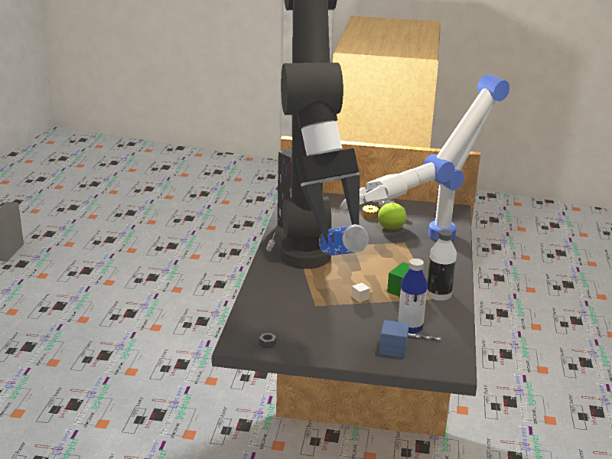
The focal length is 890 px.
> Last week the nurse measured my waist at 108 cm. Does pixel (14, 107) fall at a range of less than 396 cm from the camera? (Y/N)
N
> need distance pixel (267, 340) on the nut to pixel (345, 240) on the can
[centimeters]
33 cm
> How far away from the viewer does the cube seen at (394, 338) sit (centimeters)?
183 cm
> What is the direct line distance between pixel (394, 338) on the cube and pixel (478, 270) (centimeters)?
218 cm
